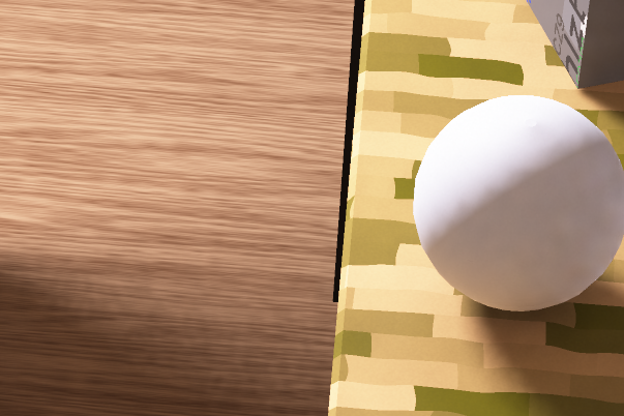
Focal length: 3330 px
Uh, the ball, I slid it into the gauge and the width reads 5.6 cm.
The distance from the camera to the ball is 85.2 cm.
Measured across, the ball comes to 5.6 cm.
